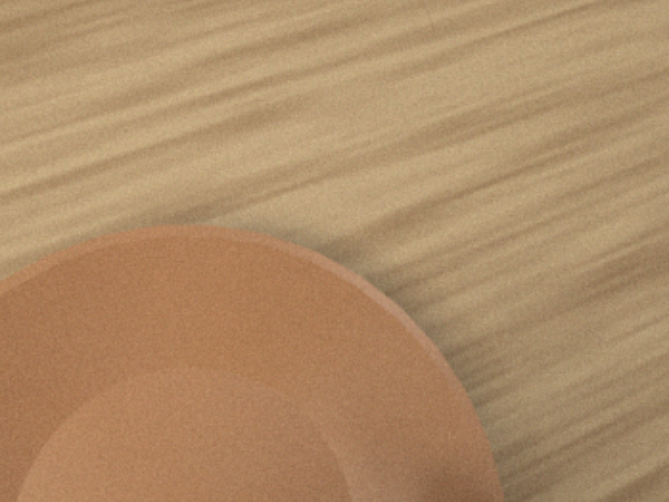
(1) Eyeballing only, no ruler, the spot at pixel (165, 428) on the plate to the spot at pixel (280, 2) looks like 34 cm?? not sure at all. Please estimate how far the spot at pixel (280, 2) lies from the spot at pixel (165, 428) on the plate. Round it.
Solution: 14 cm
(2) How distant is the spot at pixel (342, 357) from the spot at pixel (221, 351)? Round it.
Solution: 3 cm
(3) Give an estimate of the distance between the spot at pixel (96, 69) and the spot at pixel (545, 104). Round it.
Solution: 15 cm
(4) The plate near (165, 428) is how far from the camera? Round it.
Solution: 21 cm
